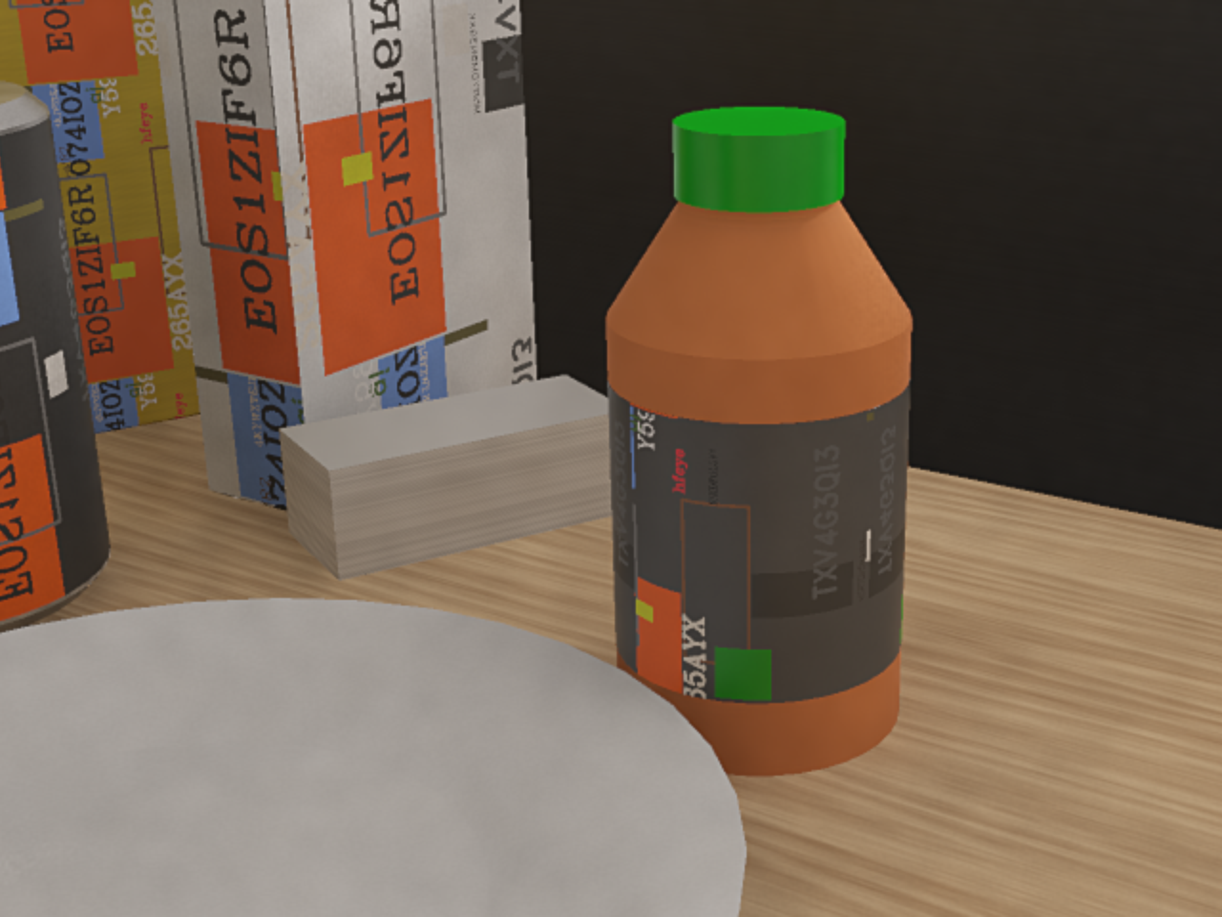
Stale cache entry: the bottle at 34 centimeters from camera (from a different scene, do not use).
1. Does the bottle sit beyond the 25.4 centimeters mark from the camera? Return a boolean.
true
